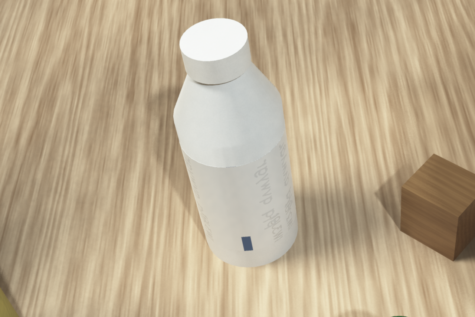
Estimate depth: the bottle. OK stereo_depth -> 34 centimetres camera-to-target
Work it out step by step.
Depth: about 34.0 cm, as given
So the depth is 34.0 cm.
